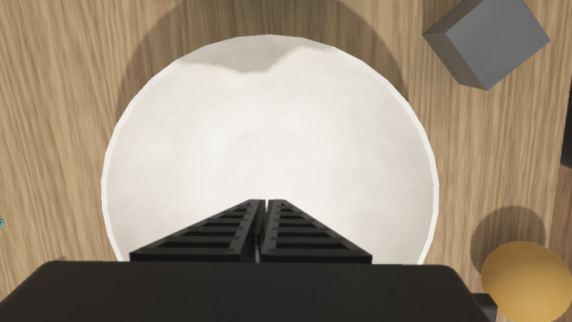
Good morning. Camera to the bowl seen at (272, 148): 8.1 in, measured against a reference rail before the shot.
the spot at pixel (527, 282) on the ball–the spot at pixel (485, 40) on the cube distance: 4.3 in.
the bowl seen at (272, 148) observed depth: 8.1 in.
